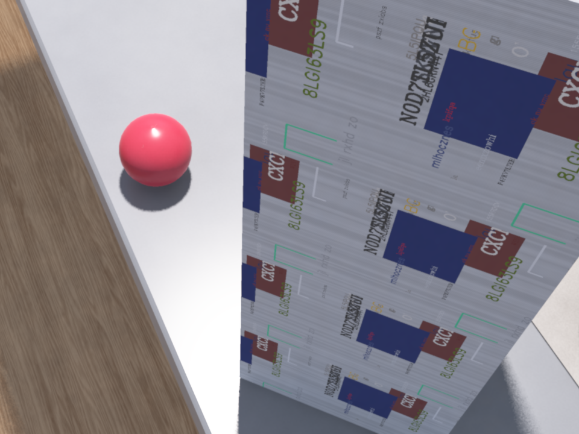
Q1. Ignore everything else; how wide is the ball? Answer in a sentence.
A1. It measures about 30 mm.

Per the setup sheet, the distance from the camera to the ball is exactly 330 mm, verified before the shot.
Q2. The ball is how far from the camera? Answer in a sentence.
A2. The answer is 330 mm.

